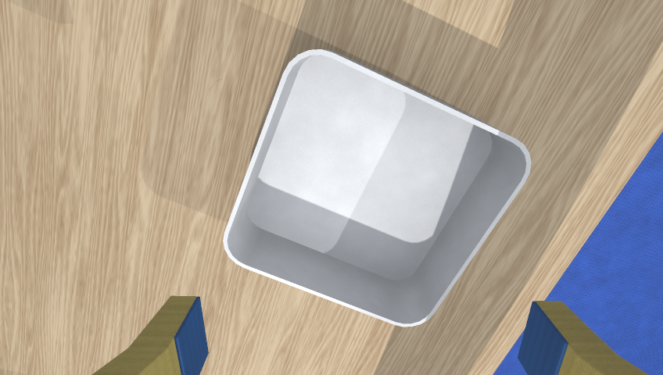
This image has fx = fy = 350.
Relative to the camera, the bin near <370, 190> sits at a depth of 10.8 inches.
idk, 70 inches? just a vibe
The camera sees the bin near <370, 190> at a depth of 10.8 inches.
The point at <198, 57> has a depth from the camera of 9.7 inches.
